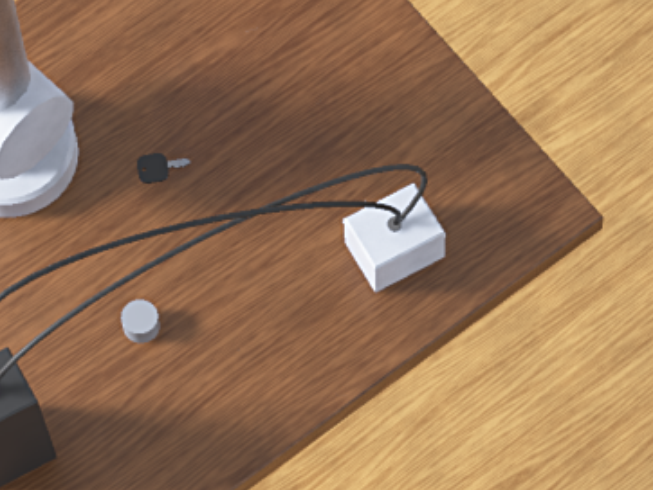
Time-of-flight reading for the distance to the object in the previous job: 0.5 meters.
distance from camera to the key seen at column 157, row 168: 2.6 meters
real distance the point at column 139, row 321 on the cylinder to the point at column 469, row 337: 1 meter
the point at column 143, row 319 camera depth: 2.6 meters
